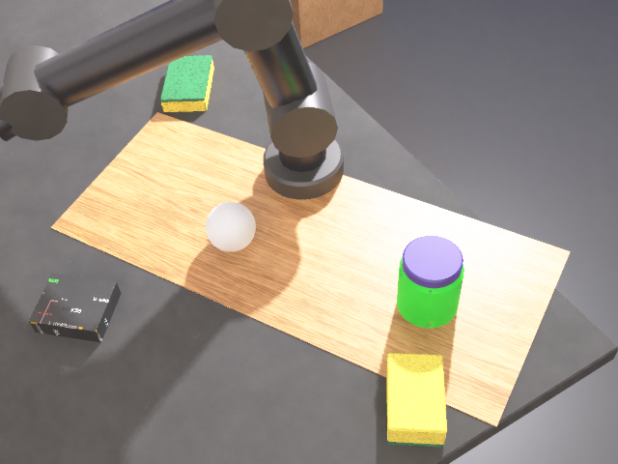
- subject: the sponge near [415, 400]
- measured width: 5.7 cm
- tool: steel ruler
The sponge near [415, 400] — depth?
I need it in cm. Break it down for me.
Real span = 5.7 cm (as stated)
Edges: (387, 400), (444, 400)
Span in the image = 444 - 387 = 57 px
Focal length ~ 760 px
Distance from the camera = focal length * real span / span in the image = 760 * 5.7 / 57 = 76.0 cm
